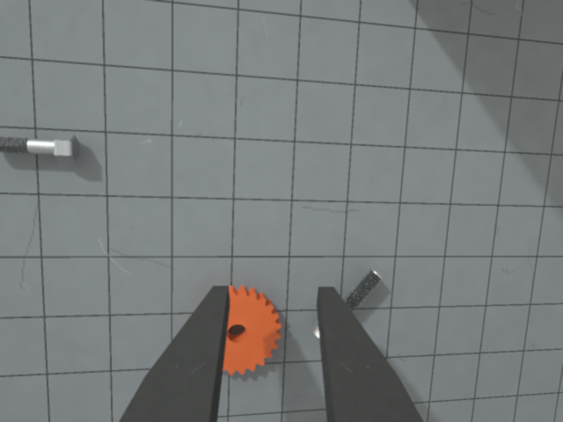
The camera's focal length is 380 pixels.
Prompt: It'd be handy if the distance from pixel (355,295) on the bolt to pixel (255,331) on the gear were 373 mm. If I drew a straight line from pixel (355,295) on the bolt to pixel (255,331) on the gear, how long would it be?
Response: 47 mm

